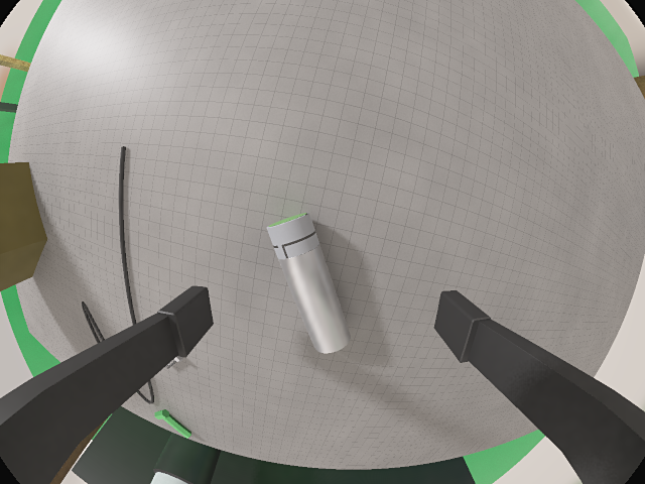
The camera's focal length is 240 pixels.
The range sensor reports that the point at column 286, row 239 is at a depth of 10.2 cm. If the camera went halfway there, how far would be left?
5.1 cm
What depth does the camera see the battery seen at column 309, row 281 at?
10.6 cm
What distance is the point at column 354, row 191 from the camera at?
11.8 cm
